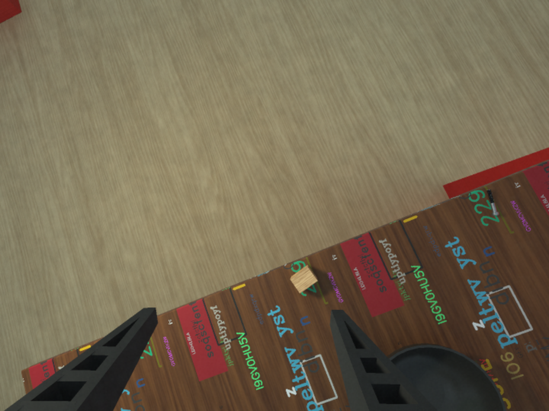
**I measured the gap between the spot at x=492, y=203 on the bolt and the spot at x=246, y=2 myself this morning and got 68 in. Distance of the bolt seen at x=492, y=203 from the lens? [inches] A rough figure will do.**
19 in

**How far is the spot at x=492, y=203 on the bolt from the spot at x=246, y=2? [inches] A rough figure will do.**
68 in

